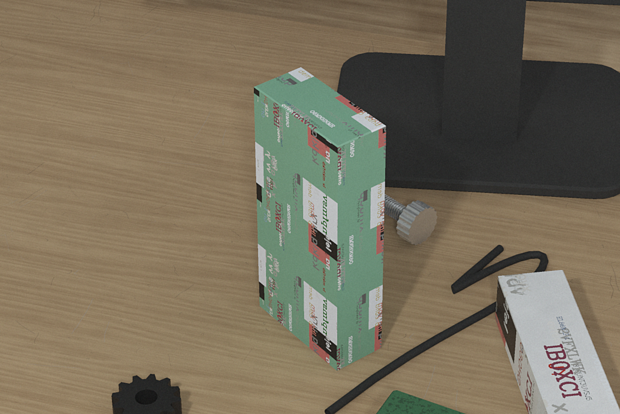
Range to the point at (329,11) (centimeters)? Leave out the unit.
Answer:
172.7
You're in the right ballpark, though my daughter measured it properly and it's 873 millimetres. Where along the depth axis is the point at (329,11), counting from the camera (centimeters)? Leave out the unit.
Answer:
87.3
